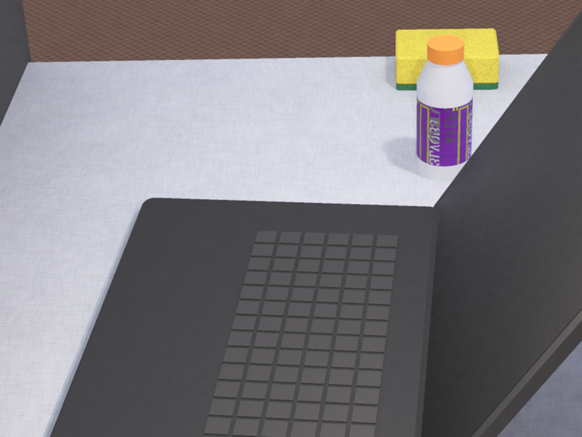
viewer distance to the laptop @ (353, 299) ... 109 cm
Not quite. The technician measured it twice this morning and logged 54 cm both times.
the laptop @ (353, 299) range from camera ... 54 cm
